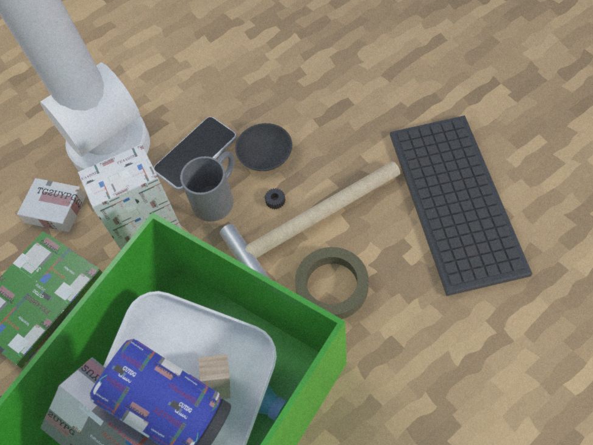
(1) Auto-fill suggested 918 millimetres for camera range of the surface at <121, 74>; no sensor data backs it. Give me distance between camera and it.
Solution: 1266 millimetres
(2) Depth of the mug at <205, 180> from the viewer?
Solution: 1114 millimetres
